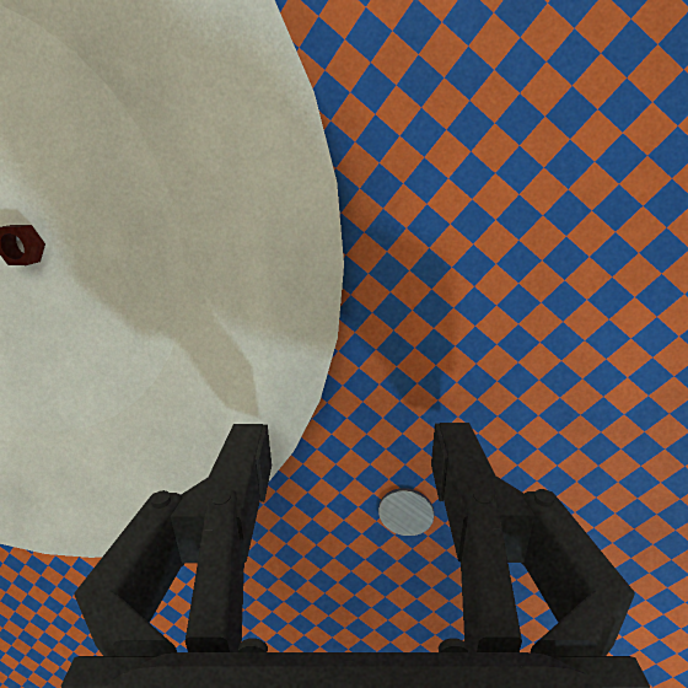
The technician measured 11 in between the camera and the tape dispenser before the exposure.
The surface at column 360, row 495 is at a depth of 7 in.
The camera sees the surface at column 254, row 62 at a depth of 5 in.
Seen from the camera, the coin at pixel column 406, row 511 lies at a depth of 7 in.
